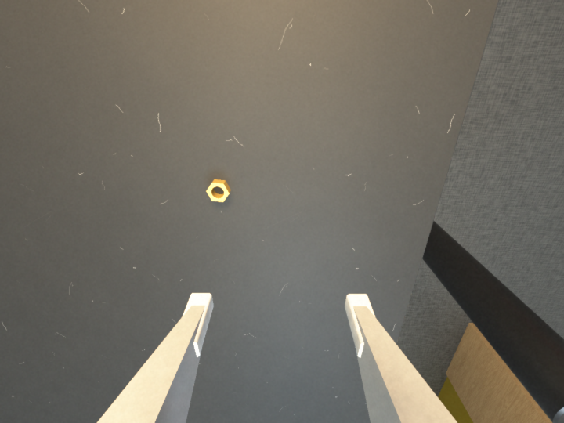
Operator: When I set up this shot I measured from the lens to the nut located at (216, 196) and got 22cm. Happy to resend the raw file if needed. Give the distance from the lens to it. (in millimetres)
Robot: 220 mm
